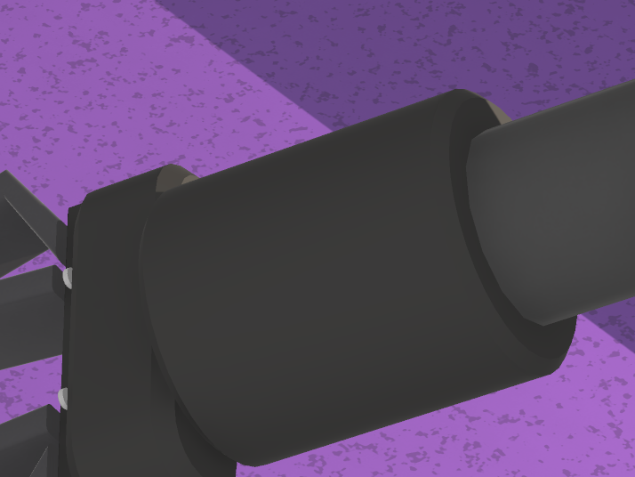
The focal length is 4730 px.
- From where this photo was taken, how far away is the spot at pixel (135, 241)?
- about 43 inches
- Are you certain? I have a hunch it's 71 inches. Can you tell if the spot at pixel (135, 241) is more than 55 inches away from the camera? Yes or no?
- no
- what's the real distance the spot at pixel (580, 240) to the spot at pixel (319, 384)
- about 3 inches
